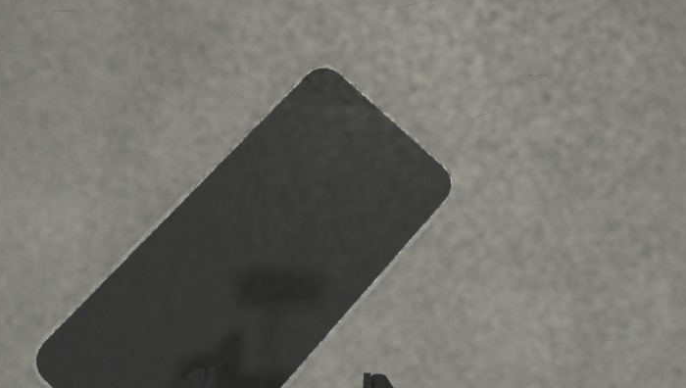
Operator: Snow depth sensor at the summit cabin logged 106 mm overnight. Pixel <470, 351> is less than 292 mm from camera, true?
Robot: yes
